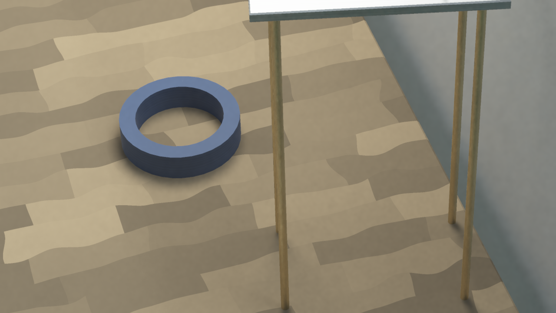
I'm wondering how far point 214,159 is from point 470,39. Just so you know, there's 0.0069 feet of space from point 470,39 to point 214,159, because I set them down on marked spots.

About 0.8 feet, going by the photo. Is 0.0069 feet a typo?

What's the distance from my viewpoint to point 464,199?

about 5.4 feet

